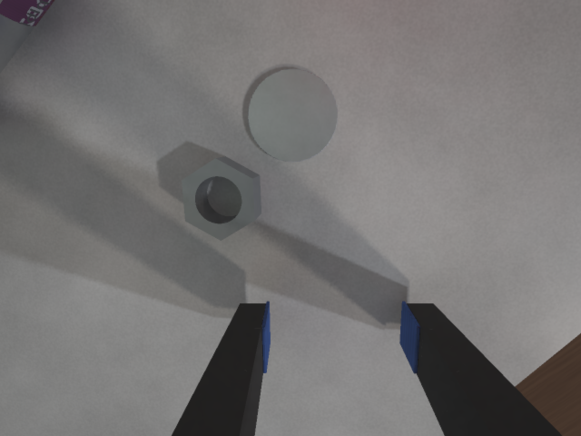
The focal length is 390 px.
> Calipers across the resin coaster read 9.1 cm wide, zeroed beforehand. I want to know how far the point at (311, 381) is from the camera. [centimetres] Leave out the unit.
12.4
